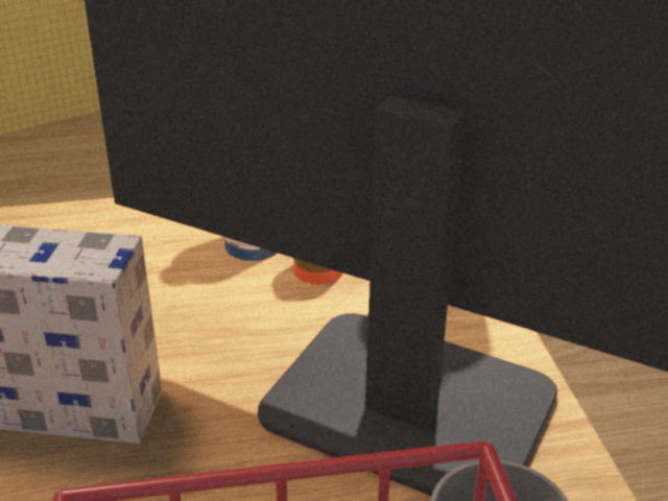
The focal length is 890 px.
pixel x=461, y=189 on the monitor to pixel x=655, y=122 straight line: 14 cm.
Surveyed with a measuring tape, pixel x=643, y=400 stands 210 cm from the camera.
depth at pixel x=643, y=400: 210 cm.
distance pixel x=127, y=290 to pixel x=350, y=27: 26 cm.
